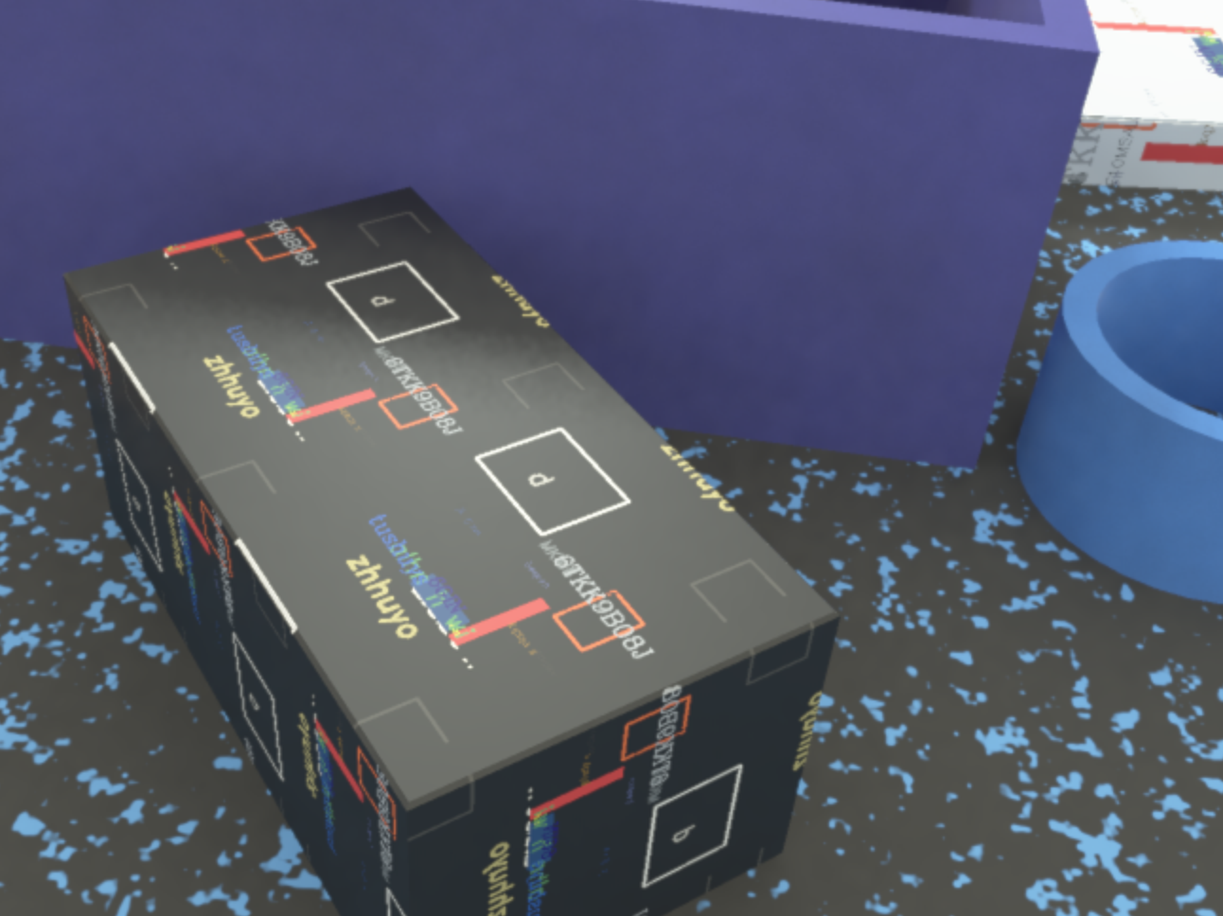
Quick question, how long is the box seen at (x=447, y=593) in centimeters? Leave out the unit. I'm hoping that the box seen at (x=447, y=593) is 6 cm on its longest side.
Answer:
17.6
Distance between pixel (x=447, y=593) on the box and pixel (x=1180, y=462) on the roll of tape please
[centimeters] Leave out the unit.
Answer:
19
